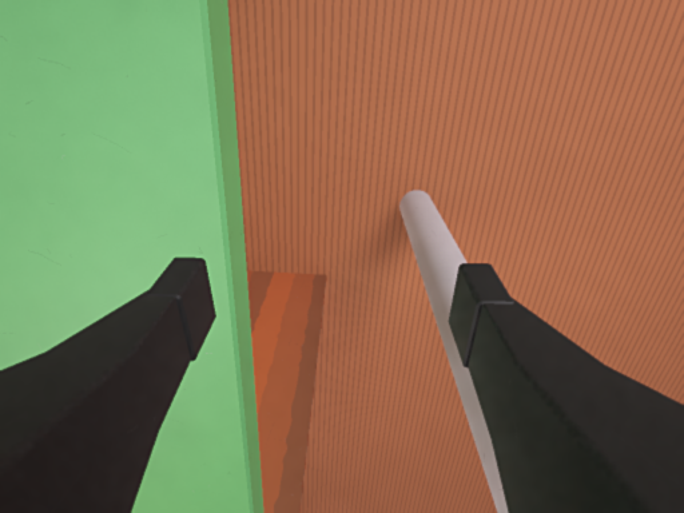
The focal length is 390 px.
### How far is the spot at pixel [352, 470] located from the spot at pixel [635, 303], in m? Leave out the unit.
1.228

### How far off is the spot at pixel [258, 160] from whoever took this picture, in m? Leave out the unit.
1.047

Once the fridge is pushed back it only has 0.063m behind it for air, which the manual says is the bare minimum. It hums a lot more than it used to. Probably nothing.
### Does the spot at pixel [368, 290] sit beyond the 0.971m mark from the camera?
yep

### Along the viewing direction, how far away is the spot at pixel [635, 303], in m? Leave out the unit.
1.226

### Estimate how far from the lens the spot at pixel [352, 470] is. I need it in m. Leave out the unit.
1.63

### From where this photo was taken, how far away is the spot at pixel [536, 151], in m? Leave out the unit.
1.019

